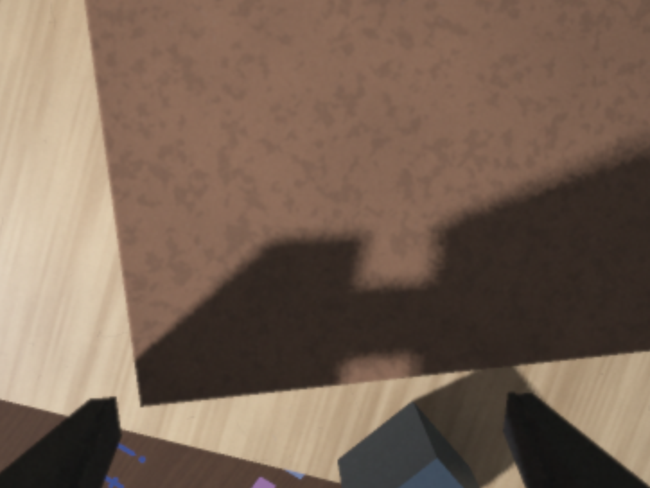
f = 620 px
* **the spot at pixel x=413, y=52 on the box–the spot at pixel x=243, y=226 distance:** 63 millimetres
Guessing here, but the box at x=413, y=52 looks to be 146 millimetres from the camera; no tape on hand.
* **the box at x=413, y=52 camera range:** 155 millimetres
